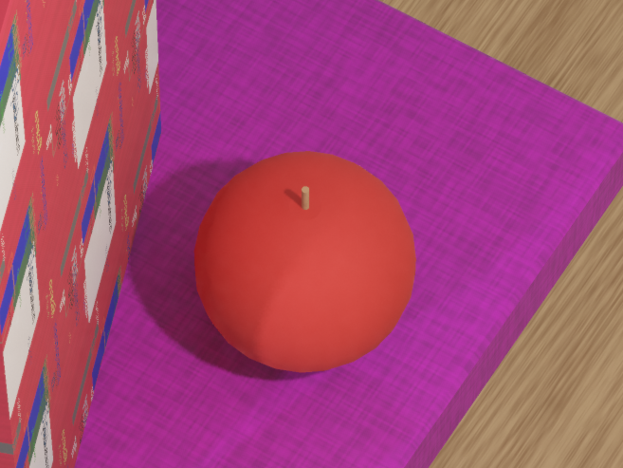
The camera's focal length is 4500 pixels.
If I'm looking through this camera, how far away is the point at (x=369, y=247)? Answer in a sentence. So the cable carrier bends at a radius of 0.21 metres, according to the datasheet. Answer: Seen from the camera, the point at (x=369, y=247) lies at a depth of 1.46 metres.
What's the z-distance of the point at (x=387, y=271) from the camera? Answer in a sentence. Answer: Measured from the camera, the point at (x=387, y=271) is 1.46 metres away.
